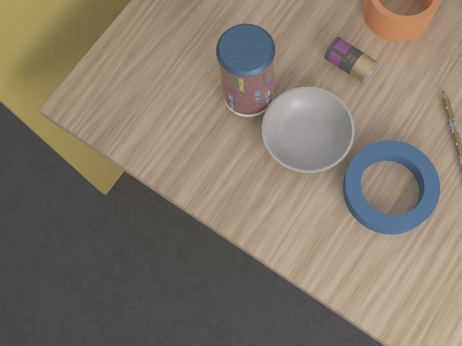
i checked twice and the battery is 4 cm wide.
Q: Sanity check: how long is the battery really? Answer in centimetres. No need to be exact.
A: 8 cm
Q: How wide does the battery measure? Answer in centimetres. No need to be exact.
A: 4 cm
